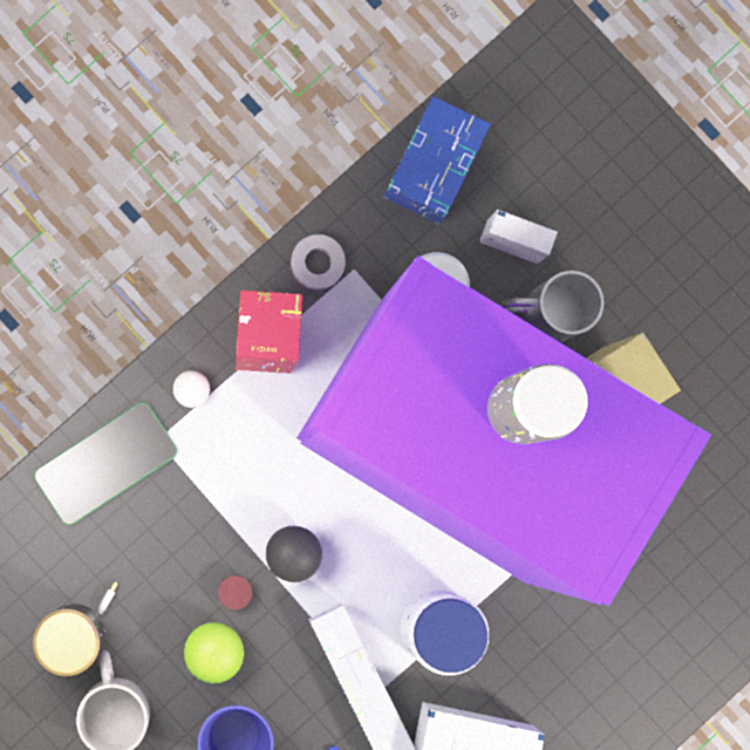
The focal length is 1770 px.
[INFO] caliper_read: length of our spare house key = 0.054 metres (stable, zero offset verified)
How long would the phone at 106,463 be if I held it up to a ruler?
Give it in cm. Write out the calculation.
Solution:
Distance from the camera: about 209.3 cm
Edges: (49, 500), (162, 426)
Size in pixels = sqrt((162 - 49)^2 + (500 - 426)^2) = 135 px
Actual size = distance from the camera * size in pixels / focal length = 209.3 * 135 / 1770 = 16.0 cm
